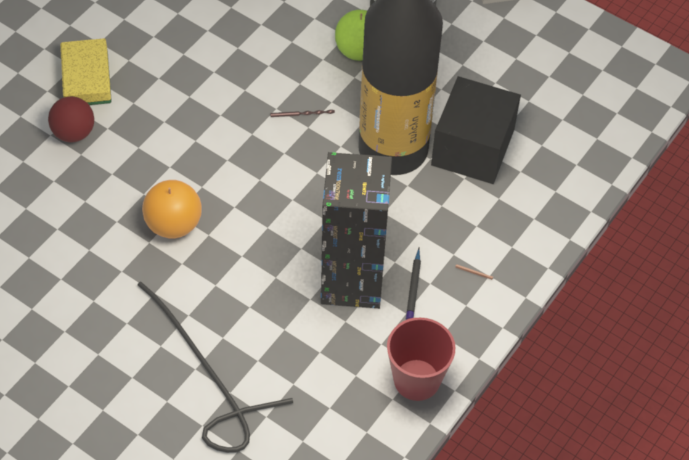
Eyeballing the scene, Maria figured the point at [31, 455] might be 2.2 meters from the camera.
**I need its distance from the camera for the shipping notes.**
Around 1.62 meters.

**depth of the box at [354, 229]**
I'd estimate 1.6 meters.

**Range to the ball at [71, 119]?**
The camera is 1.81 meters from the ball at [71, 119].

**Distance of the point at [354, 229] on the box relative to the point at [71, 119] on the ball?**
About 0.43 meters apart.

